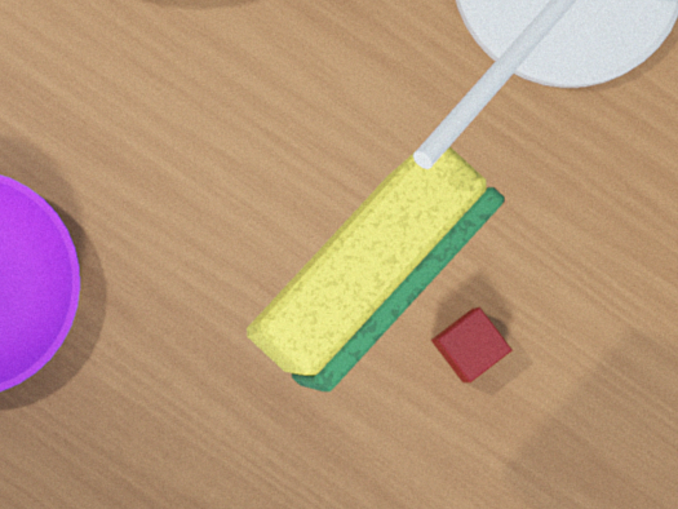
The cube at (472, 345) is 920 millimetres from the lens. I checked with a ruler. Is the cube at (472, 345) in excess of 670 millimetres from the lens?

Yes

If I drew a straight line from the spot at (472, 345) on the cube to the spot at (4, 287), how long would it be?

236 millimetres

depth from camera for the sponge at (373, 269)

580 millimetres

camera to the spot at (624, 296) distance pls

956 millimetres

